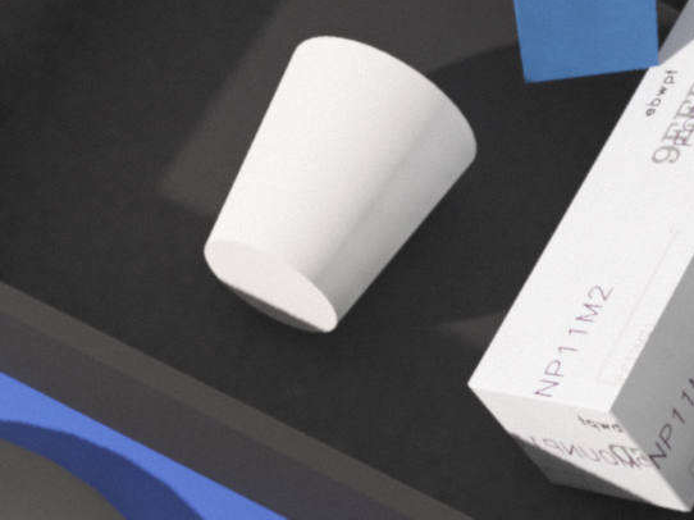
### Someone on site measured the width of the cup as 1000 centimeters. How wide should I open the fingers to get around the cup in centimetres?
I think there's been a mix-up: it looks like 7.4 centimeters, not 1000 centimeters.

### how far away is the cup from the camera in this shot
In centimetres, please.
91.6 centimeters

